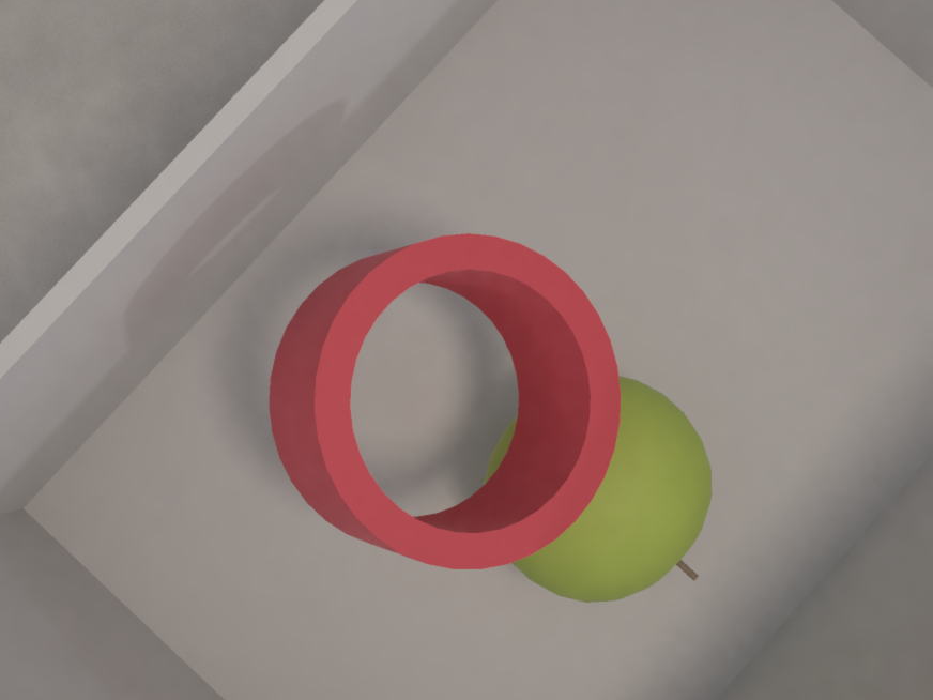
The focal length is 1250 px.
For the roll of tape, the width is 0.106 m.
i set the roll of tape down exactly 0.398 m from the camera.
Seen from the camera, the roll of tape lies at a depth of 0.398 m.
